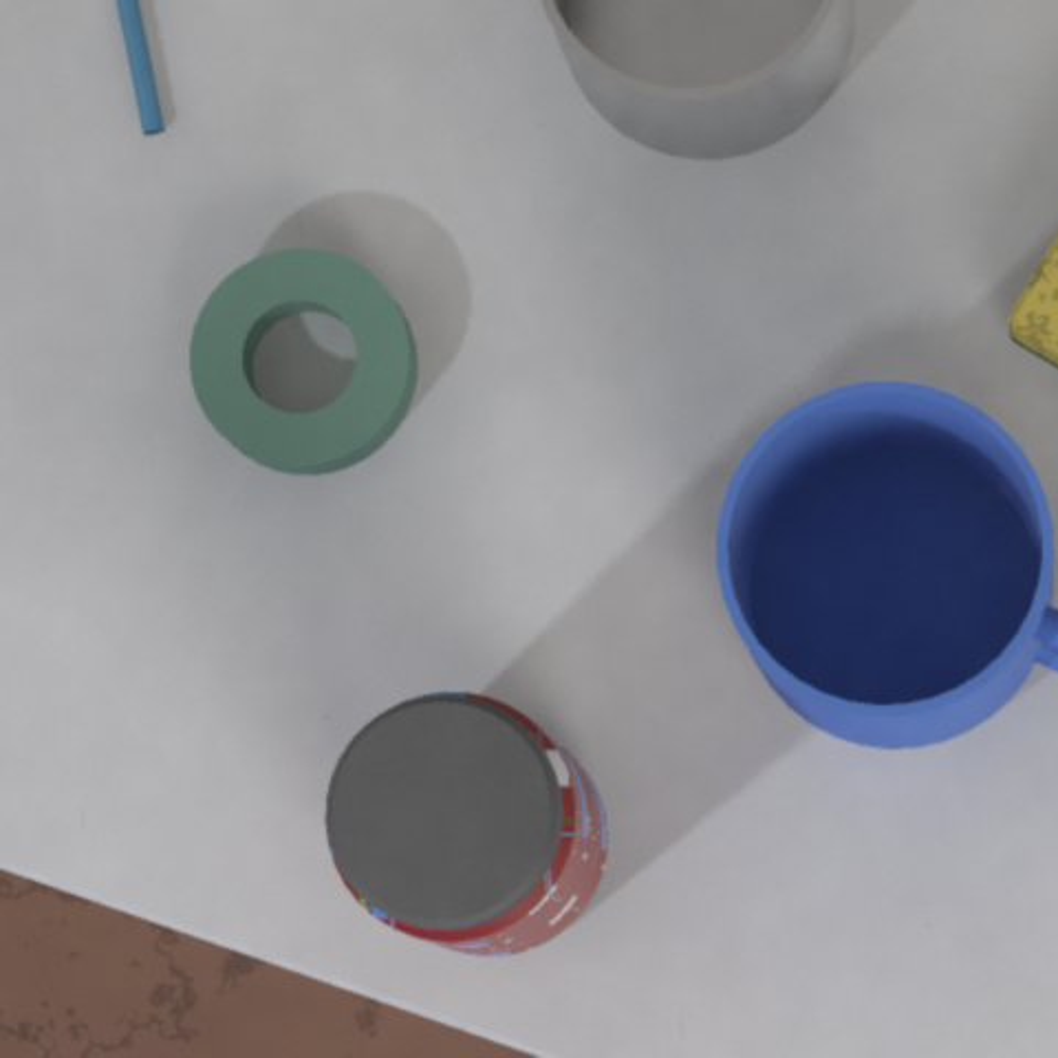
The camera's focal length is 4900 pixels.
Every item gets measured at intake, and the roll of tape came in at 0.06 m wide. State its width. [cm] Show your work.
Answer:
Physical span = 6.0 cm (given)
There's nothing to calculate: the width is 6.0 cm.
